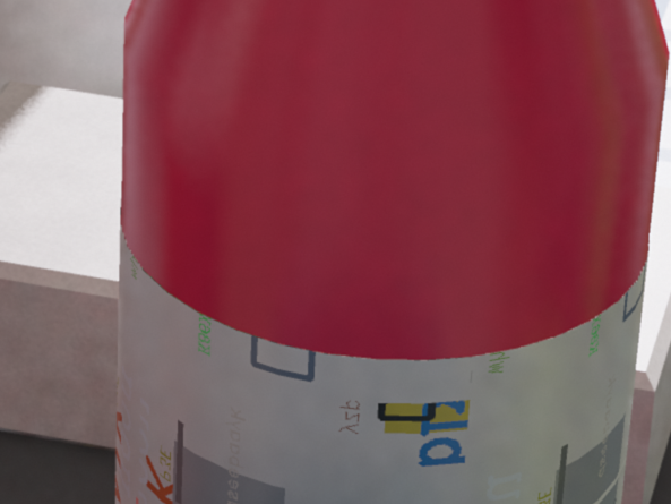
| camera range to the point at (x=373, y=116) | 34.2 centimeters. |
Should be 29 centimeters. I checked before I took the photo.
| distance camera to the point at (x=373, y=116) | 29 centimeters. |
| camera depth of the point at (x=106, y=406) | 45.3 centimeters. |
